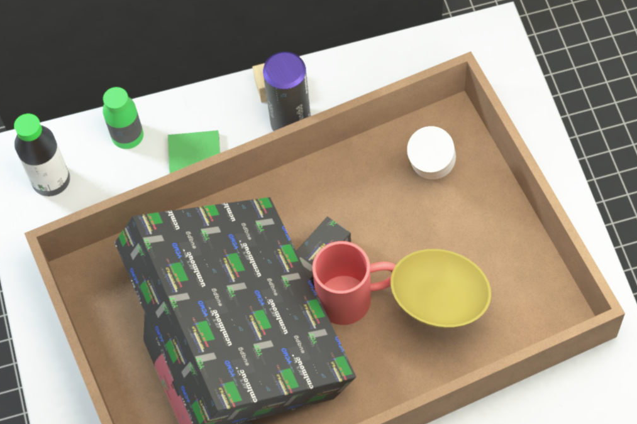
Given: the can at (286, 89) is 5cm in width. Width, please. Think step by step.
Actual size ≈ 5.0 cm (from the question)
There's nothing to calculate: the width is 5.0 cm.
